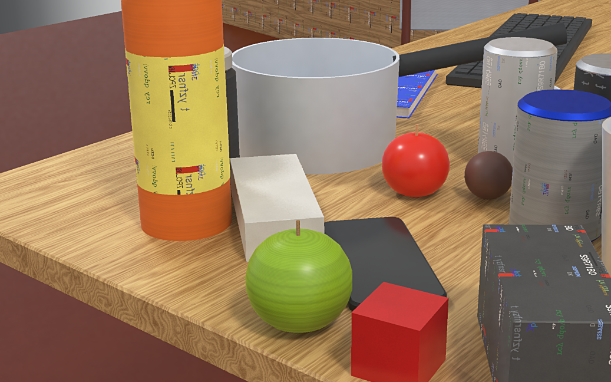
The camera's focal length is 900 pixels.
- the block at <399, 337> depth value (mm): 515
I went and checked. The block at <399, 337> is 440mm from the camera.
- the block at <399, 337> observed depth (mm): 440
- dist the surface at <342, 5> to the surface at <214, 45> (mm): 3487
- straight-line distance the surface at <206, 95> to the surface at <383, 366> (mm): 229
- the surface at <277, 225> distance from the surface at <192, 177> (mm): 69
